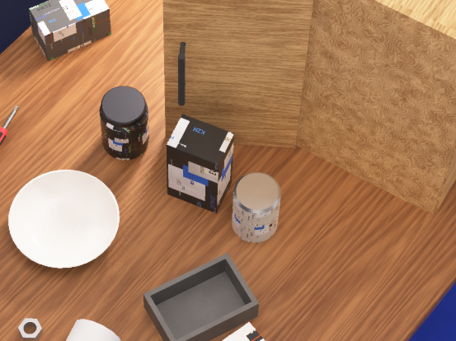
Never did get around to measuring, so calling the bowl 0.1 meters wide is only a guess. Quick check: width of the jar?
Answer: 0.08 meters
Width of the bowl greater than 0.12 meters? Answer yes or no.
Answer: Yes
